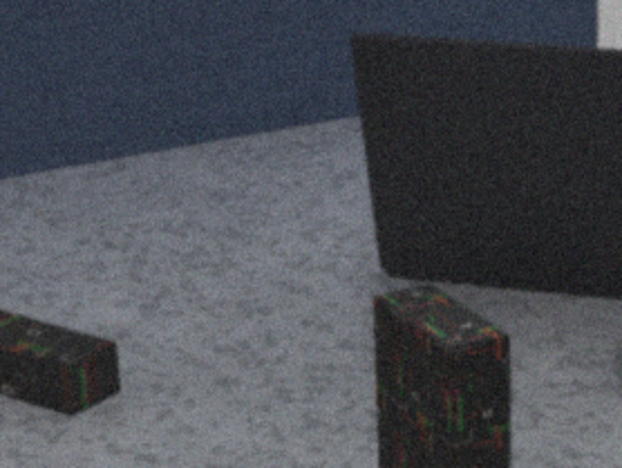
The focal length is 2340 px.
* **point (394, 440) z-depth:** 4.2 feet.
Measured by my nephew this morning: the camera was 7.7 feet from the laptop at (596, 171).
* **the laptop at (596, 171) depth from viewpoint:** 7.7 feet.
